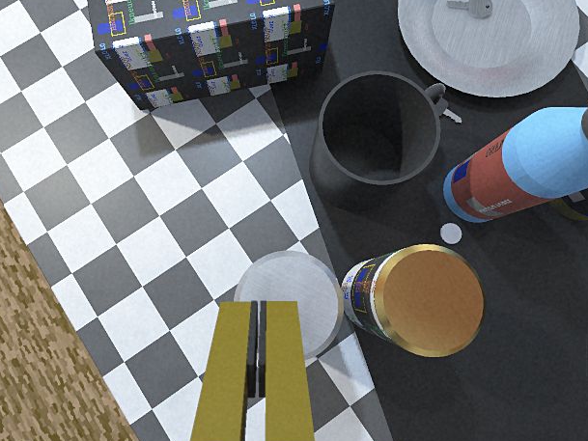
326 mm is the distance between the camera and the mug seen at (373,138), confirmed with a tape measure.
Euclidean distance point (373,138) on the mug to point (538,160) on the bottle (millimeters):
139
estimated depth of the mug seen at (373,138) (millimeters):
326
